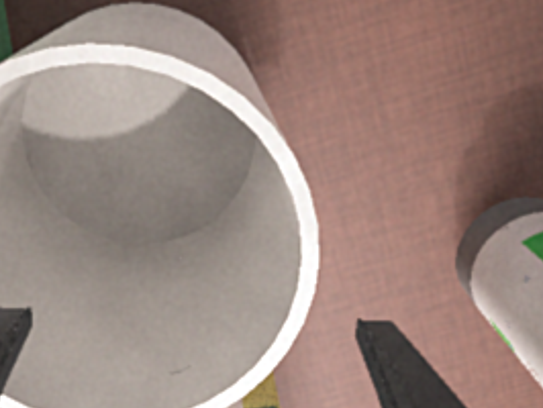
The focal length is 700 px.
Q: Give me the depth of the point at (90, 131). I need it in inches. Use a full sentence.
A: Along the camera's viewing axis, the point at (90, 131) is 8.7 inches out.
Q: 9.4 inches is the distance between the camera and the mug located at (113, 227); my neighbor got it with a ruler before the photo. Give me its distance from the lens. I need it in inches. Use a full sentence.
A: The distance between the lens and the mug located at (113, 227) is 9.4 inches.
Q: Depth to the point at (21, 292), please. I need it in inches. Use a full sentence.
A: The depth of the point at (21, 292) is 7 inches.
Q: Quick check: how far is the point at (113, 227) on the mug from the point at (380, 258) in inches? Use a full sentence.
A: The Euclidean distance from the point at (113, 227) on the mug to the point at (380, 258) measures 3.8 inches.
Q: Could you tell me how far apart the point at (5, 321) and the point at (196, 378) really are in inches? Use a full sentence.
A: In the real scene, the point at (5, 321) and the point at (196, 378) are separated by 1.9 inches, point to point.
